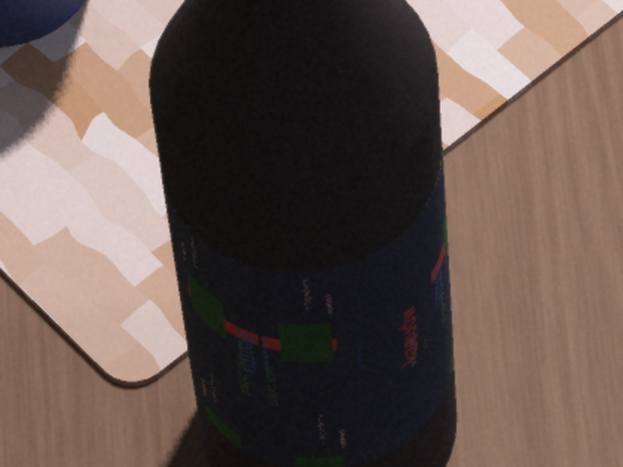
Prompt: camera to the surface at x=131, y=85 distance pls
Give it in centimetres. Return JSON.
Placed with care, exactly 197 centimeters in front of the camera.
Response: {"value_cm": 197}

